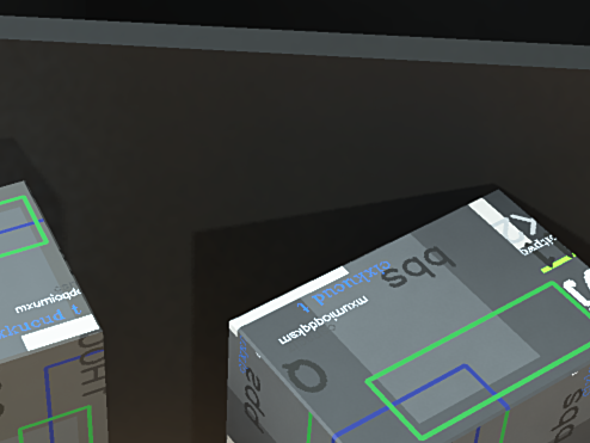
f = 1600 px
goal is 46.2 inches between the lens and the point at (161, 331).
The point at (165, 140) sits 20.8 inches from the camera.
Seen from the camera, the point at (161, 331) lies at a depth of 23.4 inches.
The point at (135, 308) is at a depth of 23.1 inches.
